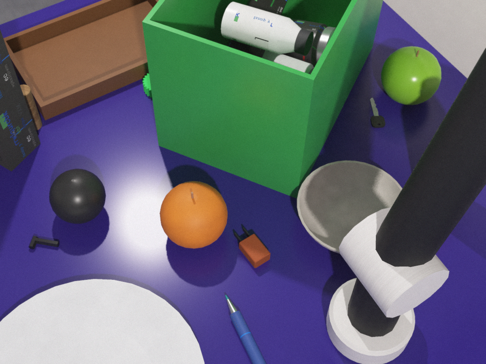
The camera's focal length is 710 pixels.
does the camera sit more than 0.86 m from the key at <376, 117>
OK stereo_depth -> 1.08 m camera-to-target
yep
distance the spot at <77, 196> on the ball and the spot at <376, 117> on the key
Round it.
0.46 m
